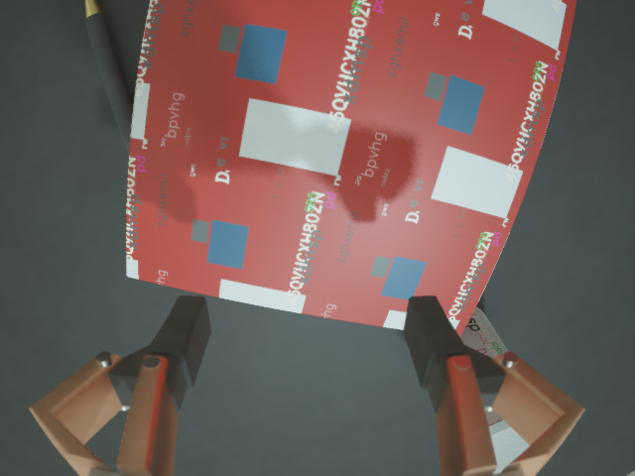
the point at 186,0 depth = 12.7 centimetres
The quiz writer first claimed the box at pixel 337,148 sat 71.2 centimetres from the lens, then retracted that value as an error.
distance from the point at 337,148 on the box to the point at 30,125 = 23 centimetres
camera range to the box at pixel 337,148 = 15.6 centimetres
